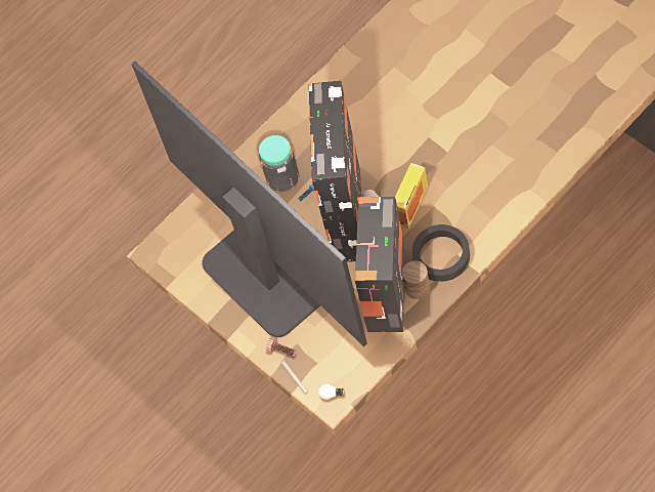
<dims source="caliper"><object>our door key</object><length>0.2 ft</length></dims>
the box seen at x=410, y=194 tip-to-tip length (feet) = 0.3
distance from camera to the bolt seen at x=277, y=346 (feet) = 10
